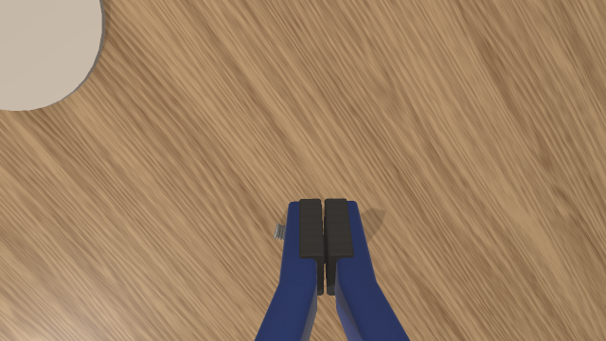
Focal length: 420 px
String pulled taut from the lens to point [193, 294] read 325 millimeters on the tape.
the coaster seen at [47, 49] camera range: 271 millimeters.
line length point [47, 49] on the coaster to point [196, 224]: 153 millimeters.
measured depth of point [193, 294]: 325 millimeters.
